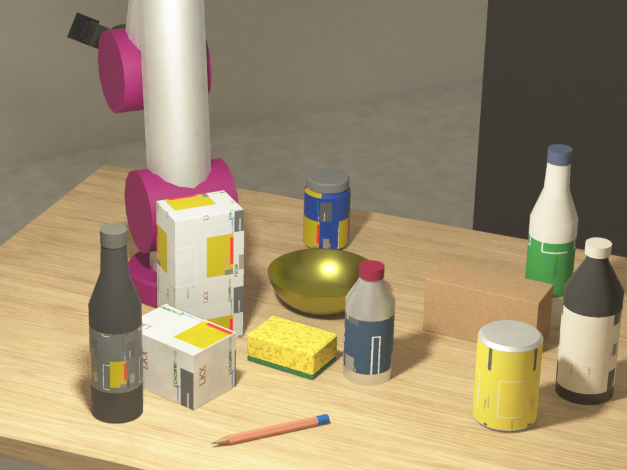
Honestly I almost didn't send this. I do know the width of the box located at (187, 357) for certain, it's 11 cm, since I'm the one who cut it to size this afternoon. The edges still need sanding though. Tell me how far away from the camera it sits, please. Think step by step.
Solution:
Real size ≈ 11.0 cm (as stated)
Edge pixels: (143, 356), (235, 358)
Size in the image = √((235 - 143)² + (358 - 356)²) = 92 px
Focal length ≈ 1880 px
Distance from the camera = focal length × real size / size in the image = 1880 × 11.0 / 92 = 224.8 cm
